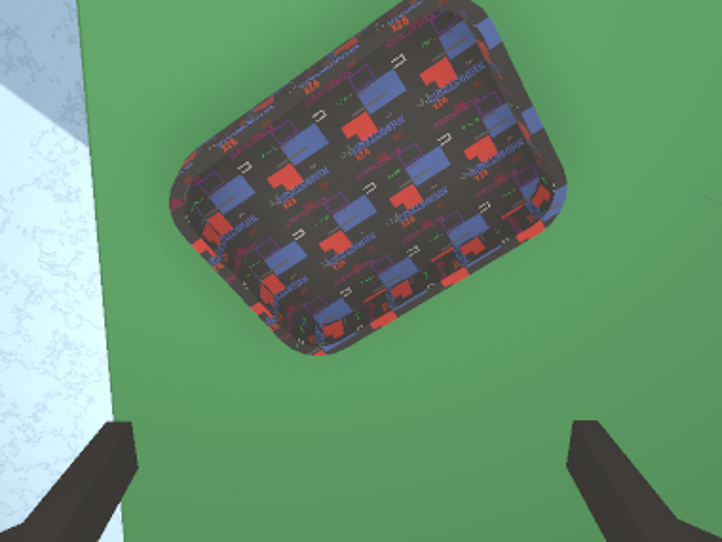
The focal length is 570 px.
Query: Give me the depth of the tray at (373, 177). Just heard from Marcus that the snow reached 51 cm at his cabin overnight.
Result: 33.7 cm
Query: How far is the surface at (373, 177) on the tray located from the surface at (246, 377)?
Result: 16.9 cm
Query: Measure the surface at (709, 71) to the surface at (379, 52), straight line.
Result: 19.3 cm
